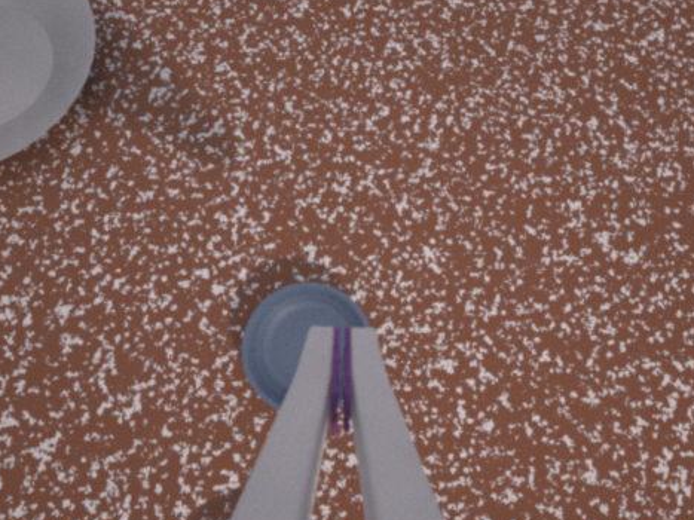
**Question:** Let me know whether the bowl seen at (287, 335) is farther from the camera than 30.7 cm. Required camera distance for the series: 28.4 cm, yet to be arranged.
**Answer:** no

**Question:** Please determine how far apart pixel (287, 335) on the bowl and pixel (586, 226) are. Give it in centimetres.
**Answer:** 22.1 cm

